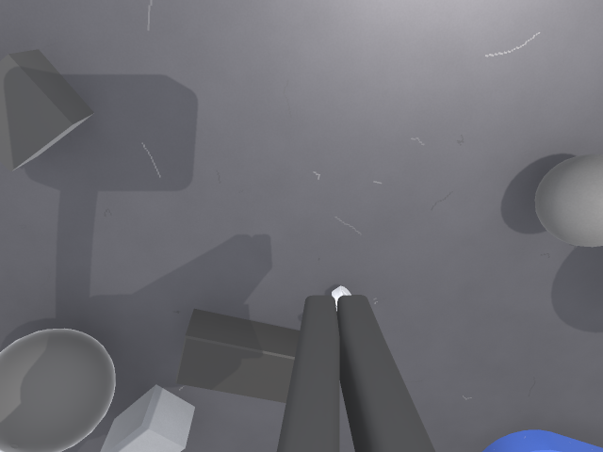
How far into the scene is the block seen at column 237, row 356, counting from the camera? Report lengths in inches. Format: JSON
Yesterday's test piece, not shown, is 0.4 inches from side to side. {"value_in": 8.9}
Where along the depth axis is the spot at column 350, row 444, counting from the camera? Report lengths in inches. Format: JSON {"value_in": 12.1}
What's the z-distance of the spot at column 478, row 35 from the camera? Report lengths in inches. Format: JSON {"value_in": 6.7}
